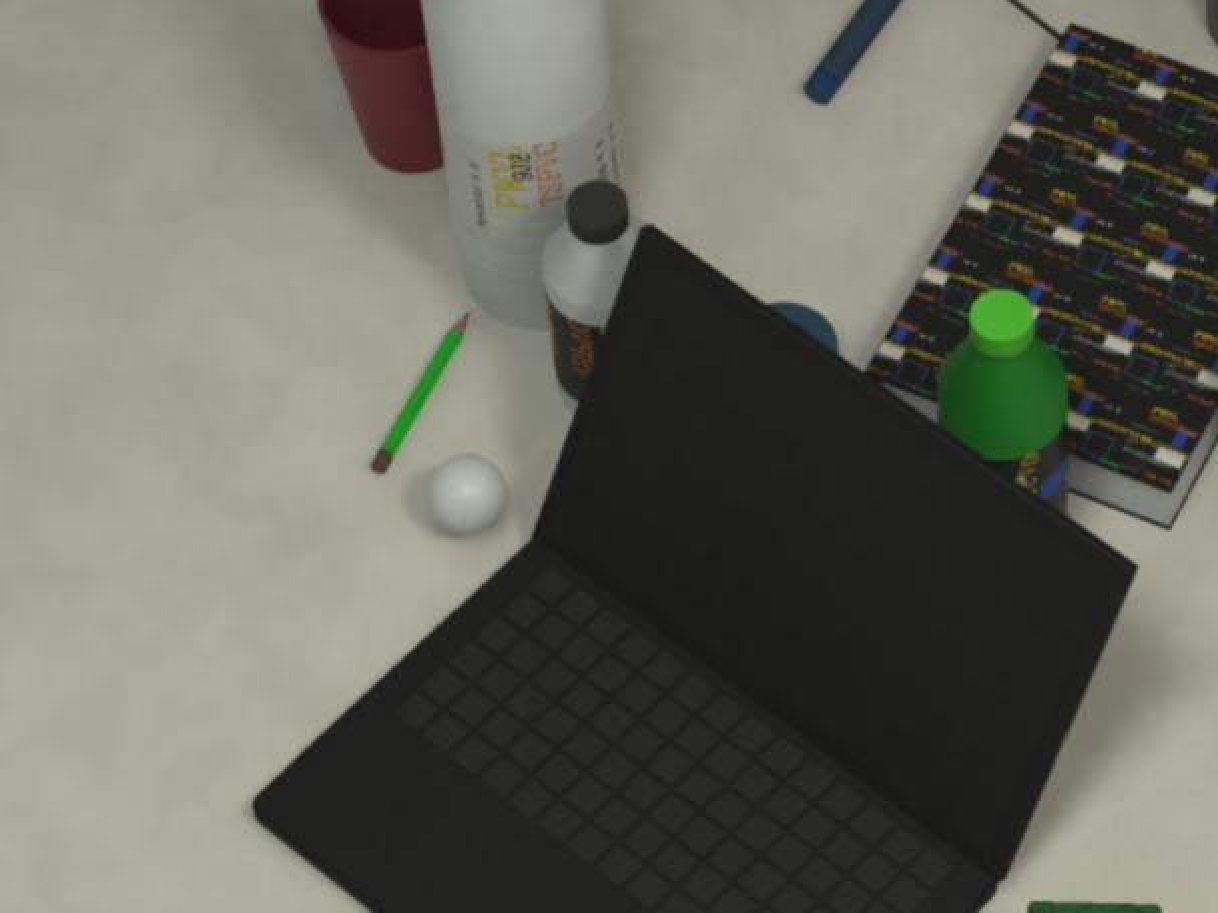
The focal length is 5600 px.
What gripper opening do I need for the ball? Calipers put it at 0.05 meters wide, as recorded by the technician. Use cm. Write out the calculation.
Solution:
Real size = 5.0 cm (given)
No estimate is needed, so the answer is 5.0 cm.
